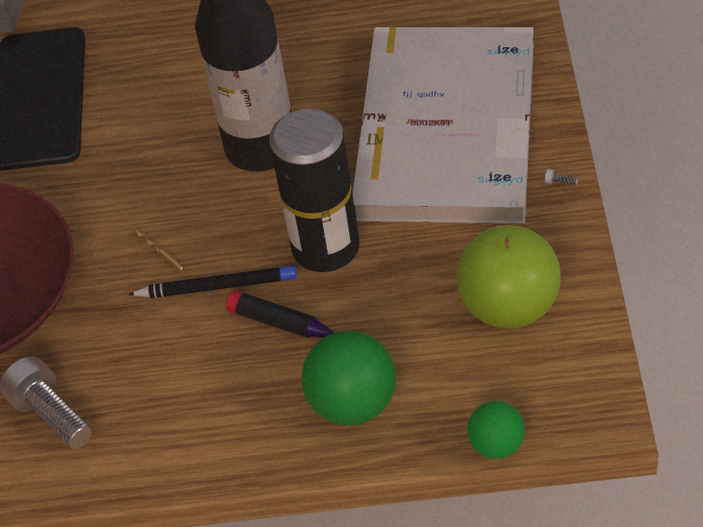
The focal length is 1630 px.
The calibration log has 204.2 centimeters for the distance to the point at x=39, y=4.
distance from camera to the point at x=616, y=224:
305.7 centimeters
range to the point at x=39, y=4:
204.2 centimeters
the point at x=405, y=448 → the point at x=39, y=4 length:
80.9 centimeters
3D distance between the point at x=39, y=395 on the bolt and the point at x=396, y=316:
37.3 centimeters
